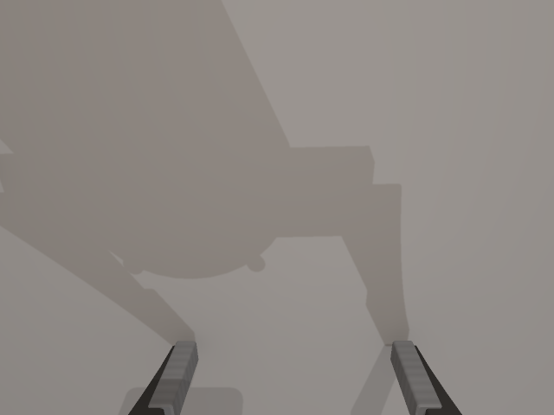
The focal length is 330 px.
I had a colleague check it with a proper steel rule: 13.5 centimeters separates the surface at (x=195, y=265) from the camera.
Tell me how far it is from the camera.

13.5 centimeters

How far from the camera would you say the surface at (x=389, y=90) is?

10.7 centimeters

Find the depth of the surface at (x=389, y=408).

16.4 centimeters

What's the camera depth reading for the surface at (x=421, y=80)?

10.6 centimeters

